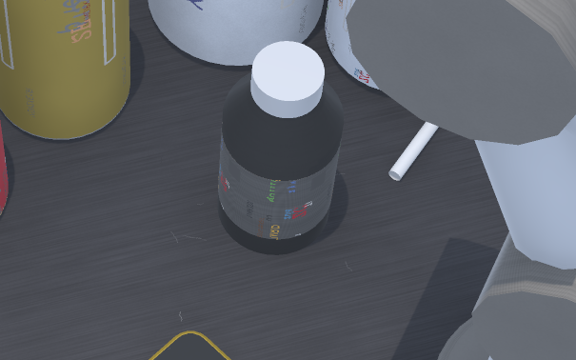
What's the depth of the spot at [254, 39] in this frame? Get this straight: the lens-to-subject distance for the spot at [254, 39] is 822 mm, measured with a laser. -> That's given as 822 mm.
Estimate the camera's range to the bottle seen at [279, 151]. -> The camera is 728 mm from the bottle seen at [279, 151].
